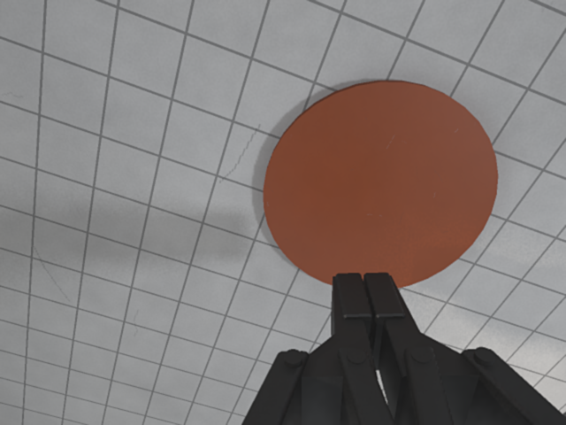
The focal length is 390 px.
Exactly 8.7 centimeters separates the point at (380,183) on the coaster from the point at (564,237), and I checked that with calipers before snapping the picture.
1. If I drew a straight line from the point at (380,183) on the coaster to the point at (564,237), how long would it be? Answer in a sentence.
As the crow flies, the point at (380,183) on the coaster to the point at (564,237) is 8.7 centimeters.
